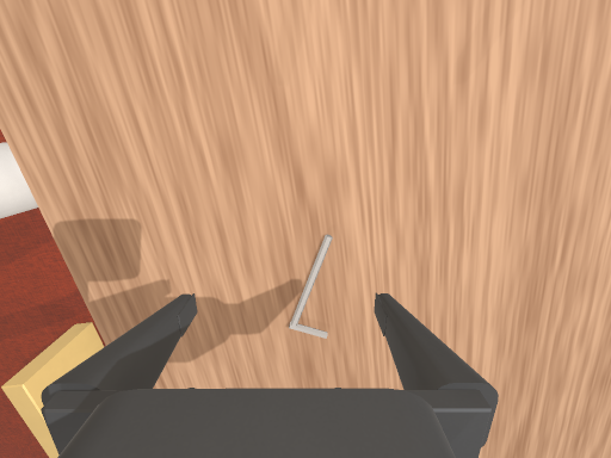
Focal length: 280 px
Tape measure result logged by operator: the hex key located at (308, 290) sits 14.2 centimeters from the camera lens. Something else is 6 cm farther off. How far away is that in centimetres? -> 20.2 cm.
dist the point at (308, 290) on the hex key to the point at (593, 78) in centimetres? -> About 14.9 cm.
